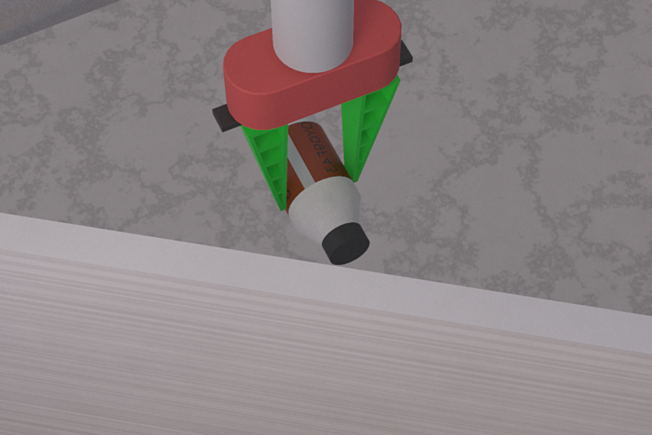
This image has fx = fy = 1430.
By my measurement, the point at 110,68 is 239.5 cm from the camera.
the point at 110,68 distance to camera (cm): 239.5
